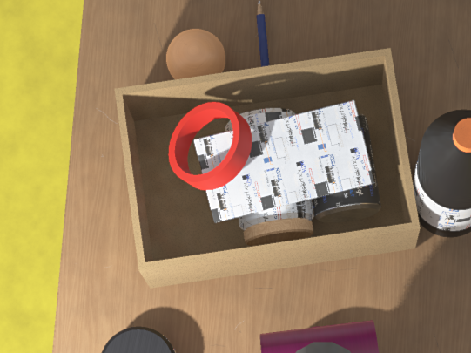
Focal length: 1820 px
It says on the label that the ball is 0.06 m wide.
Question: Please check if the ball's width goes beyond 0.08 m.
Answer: no

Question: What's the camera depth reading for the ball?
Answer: That's 1.9 m.

